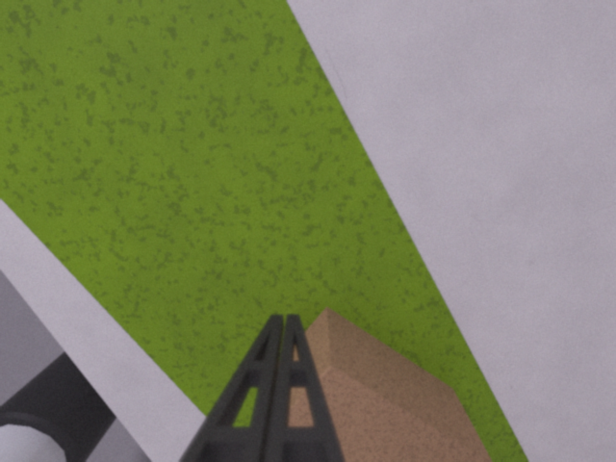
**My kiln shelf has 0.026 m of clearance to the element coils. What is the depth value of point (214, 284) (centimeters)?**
The depth is 21.1 cm.

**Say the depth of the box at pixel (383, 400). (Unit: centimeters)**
Roughly 16.5 cm from the viewpoint.

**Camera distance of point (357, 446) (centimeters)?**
Estimated at 17.7 cm.

